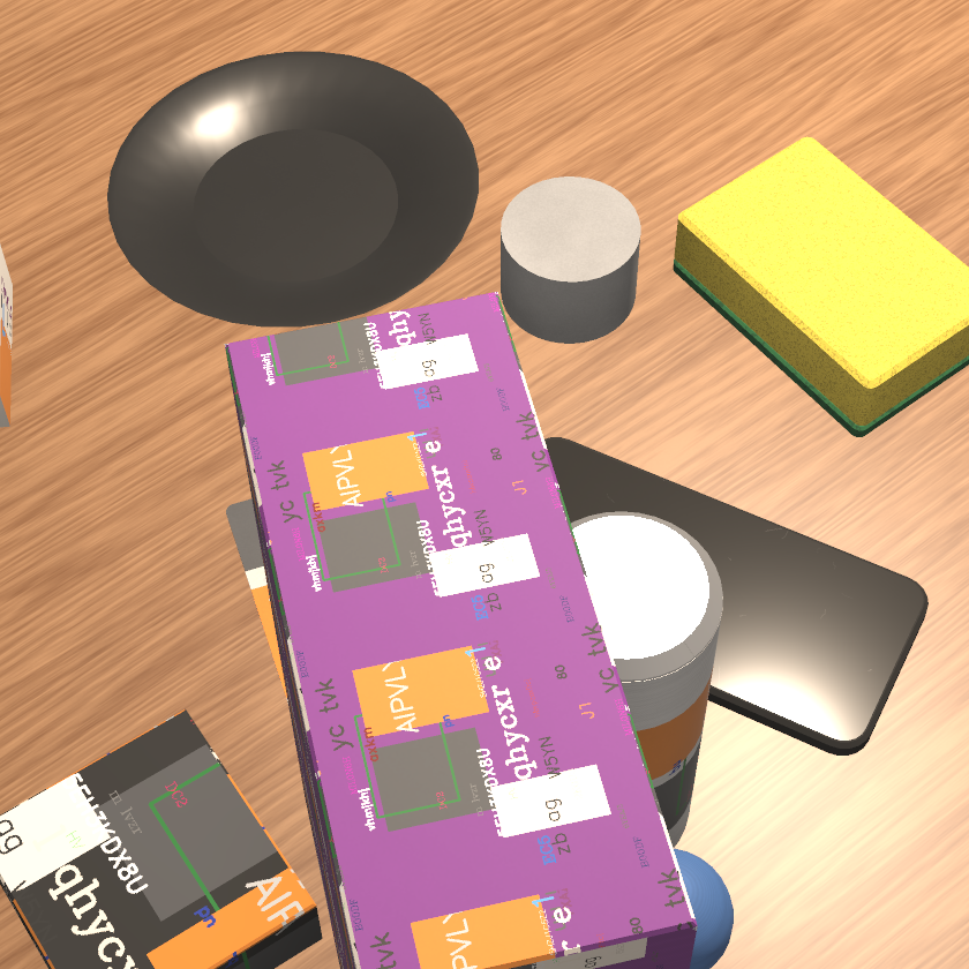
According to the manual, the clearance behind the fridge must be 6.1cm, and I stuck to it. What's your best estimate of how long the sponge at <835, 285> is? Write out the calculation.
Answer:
Depth ≈ 76.3 cm
Edges: (729, 183), (944, 381)
Apparent span = sqrt((944 - 729)^2 + (381 - 183)^2) = 292 px
Focal length ≈ 2080 px
Actual span = depth * apparent span / focal length = 76.3 * 292 / 2080 = 10.7 cm
